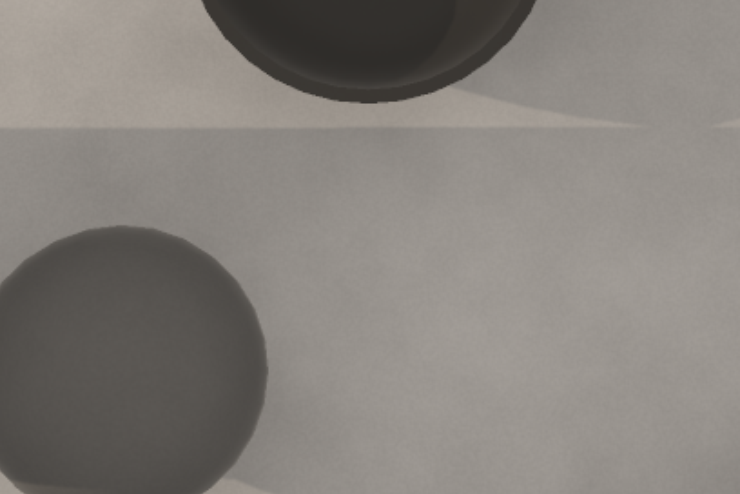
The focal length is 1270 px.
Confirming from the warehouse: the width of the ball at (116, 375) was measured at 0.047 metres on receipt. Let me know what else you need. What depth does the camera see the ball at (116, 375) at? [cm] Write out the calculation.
True span: about 4.7 cm (your figure)
Opposite edges: (10, 481), (223, 268)
Span in pixels = sqrt((223 - 10)^2 + (481 - 268)^2) = 301 px
Depth = focal length * true span / span in pixels = 1270 * 4.7 / 301 = 19.8 cm
